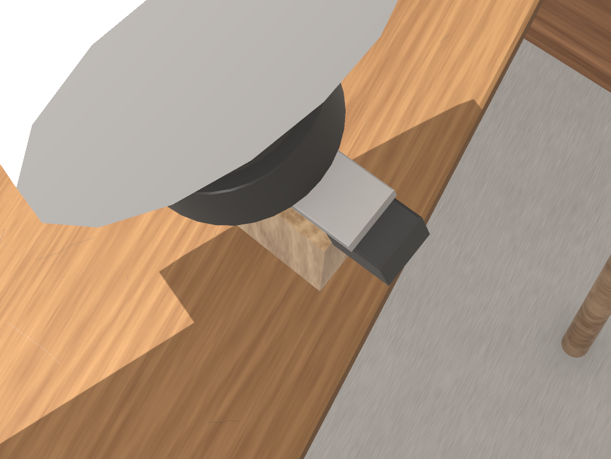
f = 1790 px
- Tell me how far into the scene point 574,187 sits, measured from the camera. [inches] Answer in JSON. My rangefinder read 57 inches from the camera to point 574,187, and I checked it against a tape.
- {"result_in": 57}
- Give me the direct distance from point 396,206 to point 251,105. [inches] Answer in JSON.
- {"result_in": 3.8}
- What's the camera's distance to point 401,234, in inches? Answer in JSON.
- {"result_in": 16.1}
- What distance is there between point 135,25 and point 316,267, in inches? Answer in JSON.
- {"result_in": 8.1}
